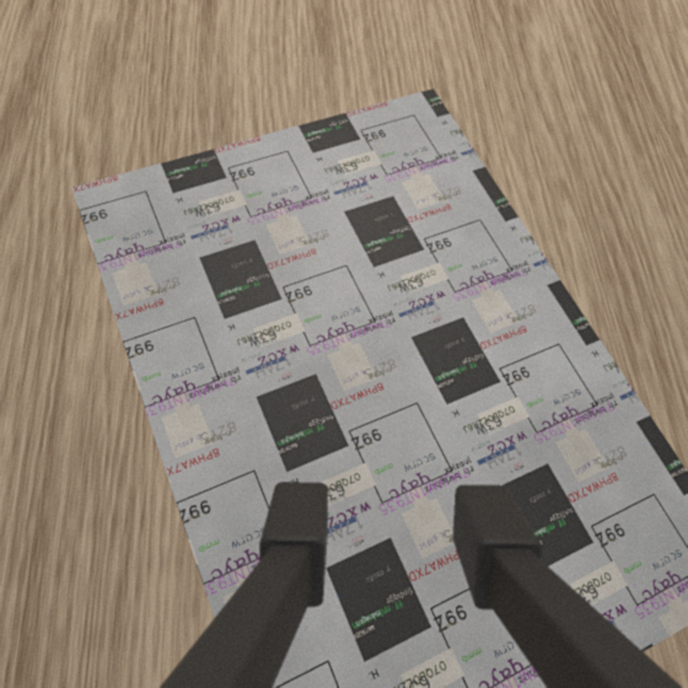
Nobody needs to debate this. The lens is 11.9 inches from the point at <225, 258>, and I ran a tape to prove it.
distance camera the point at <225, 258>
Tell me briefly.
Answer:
The z-distance from the camera to the point at <225, 258> is 11.9 inches.
